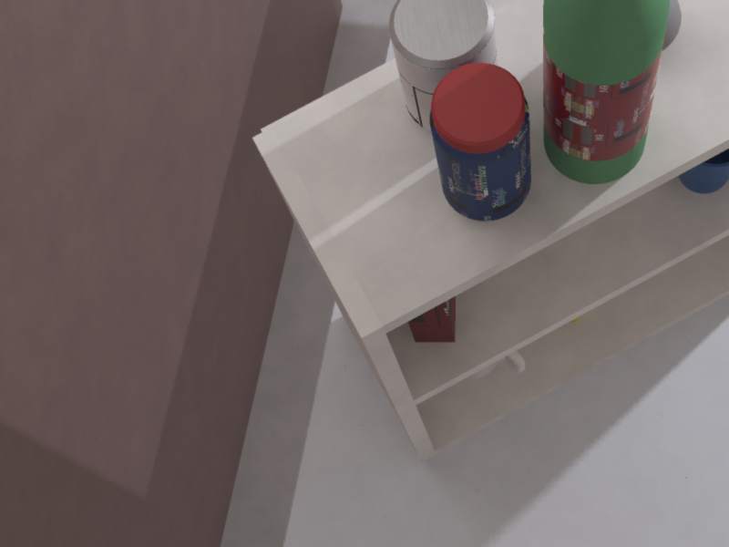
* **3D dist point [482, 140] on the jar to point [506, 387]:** 57.3 centimetres.
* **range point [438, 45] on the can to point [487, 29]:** 3.5 centimetres.
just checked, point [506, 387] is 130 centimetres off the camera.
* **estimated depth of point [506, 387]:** 130 centimetres.
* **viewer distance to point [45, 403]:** 125 centimetres.
